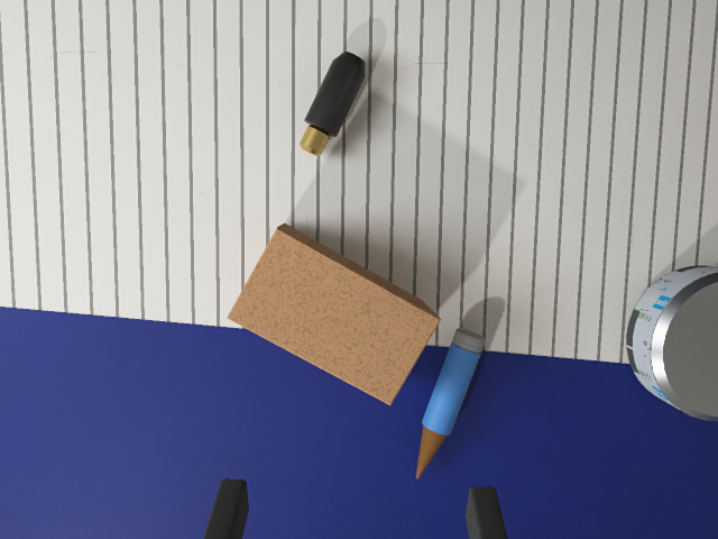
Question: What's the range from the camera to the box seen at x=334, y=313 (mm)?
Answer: 281mm

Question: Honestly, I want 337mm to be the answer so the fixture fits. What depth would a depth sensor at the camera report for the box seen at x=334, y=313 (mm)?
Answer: 281mm

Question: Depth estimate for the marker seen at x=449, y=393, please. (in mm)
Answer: 328mm

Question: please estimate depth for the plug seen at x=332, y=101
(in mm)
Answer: 304mm

